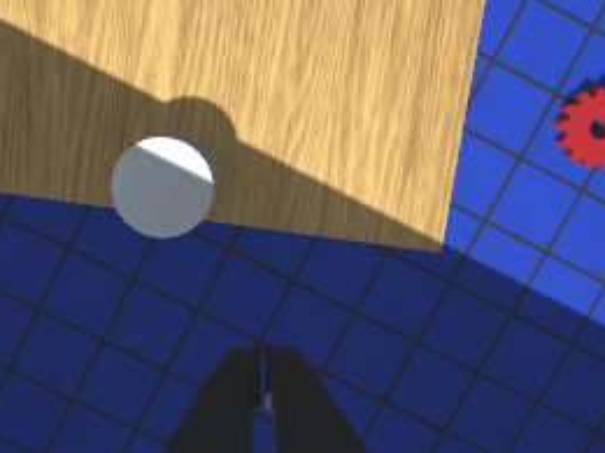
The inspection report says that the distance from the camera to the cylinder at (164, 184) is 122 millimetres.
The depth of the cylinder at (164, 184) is 122 millimetres.
